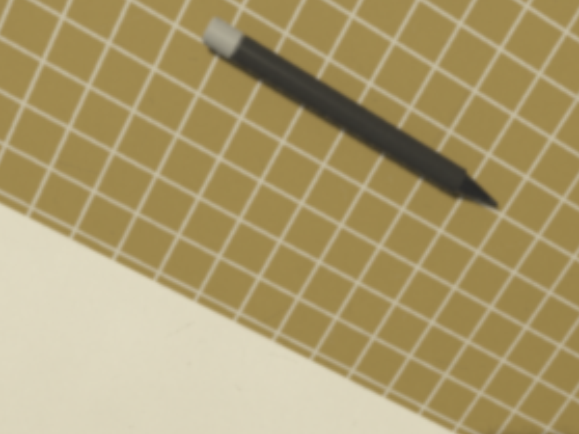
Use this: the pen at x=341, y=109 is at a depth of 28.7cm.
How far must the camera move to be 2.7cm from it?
26cm
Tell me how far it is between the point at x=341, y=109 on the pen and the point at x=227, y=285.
7.2cm
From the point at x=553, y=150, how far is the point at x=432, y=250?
5cm
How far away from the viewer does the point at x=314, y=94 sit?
28.6cm
